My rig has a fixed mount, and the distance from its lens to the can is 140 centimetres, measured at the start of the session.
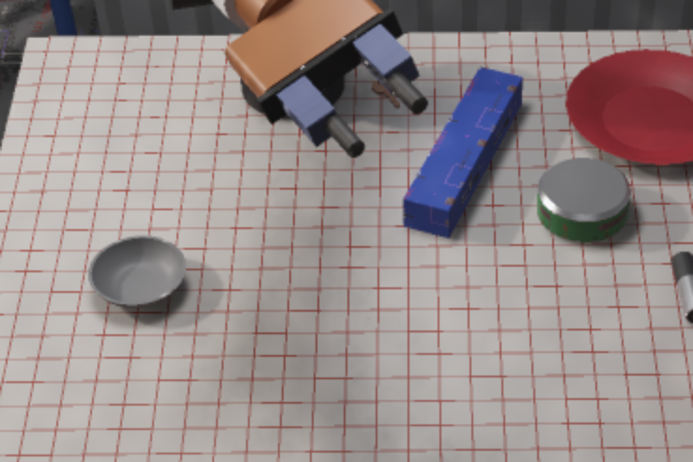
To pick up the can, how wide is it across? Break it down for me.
Distance ≈ 140.0 cm, as given
Edges: (538, 200), (628, 200)
Span in the image = 628 - 538 = 90 px
Focal length ≈ 1600 px
Actual span = distance · span in the image / focal length = 140.0 · 90 / 1600 = 7.9 cm
